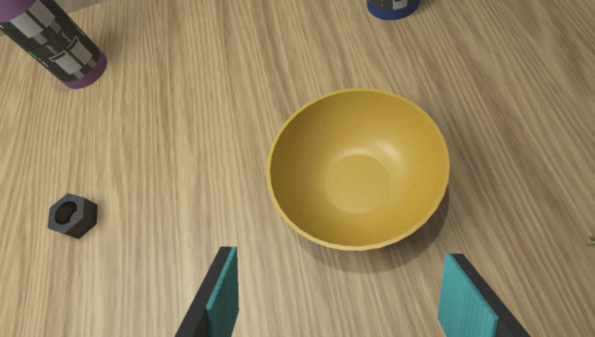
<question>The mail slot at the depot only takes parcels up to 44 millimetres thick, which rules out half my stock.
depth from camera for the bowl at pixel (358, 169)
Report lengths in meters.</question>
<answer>0.348 m</answer>
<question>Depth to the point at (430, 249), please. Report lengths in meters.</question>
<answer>0.308 m</answer>
